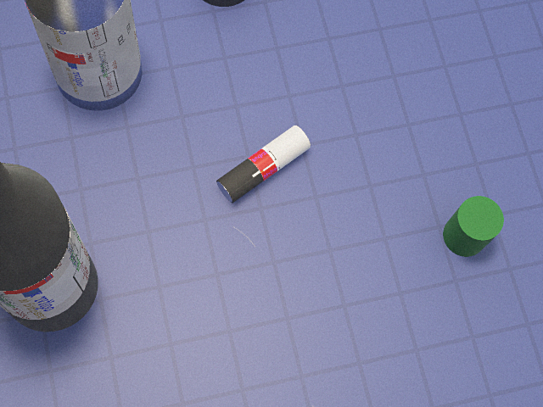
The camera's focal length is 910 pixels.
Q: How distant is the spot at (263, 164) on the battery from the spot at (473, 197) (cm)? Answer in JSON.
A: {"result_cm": 13.5}
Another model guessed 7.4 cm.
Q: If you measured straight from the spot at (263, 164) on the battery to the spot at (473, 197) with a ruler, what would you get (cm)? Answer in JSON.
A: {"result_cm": 13.5}
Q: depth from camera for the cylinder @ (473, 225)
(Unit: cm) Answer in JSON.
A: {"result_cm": 56.2}
